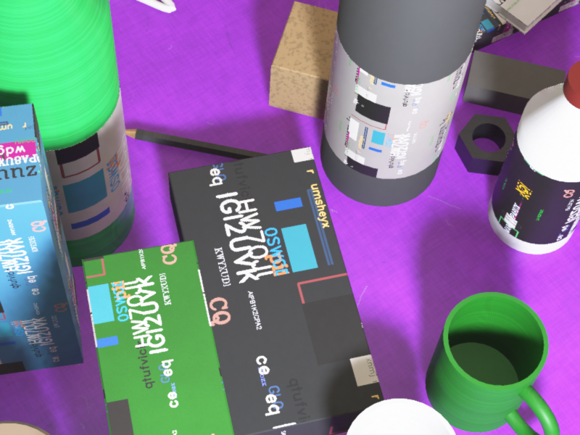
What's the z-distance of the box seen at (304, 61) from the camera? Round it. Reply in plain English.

The depth at the box seen at (304, 61) is 91 centimetres.

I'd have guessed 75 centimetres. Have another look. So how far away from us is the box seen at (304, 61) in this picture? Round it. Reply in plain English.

Along the camera's viewing axis, the box seen at (304, 61) is 91 centimetres out.

